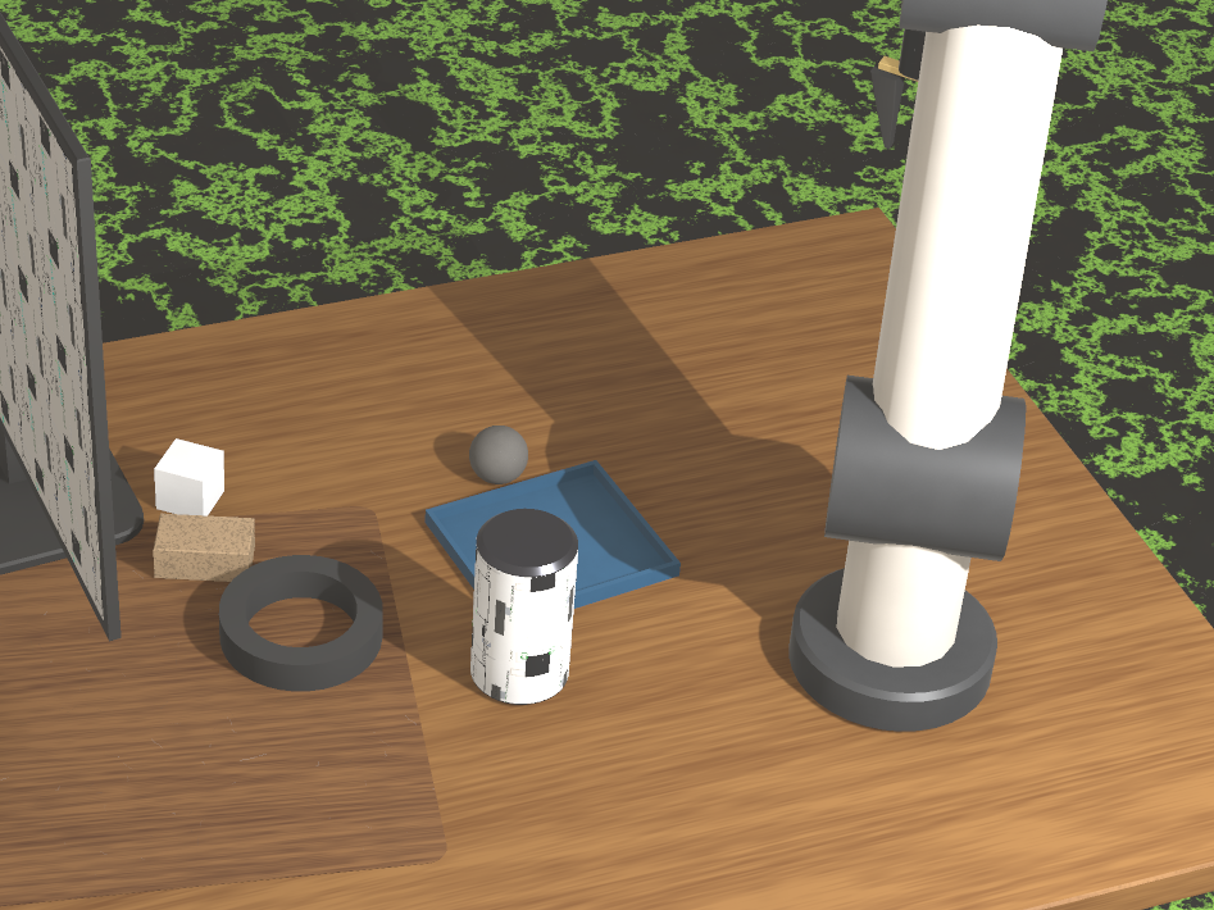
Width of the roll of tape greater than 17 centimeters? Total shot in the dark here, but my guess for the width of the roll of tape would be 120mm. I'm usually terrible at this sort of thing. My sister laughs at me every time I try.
No.
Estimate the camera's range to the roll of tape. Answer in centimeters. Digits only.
186
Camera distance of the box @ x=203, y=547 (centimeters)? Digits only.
194
